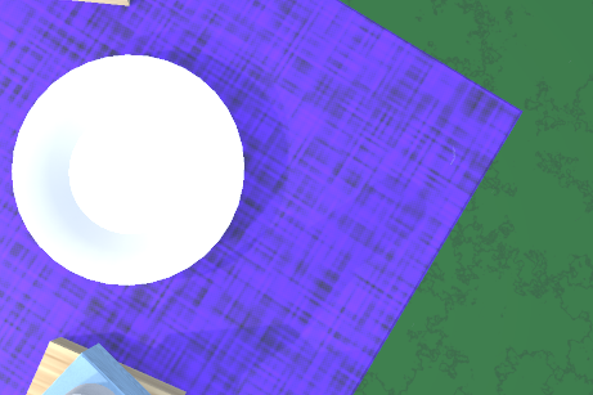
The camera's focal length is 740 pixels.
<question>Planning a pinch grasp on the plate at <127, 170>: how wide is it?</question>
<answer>~14.3 cm</answer>
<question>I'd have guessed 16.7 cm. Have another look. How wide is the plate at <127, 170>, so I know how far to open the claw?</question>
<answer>~14.3 cm</answer>
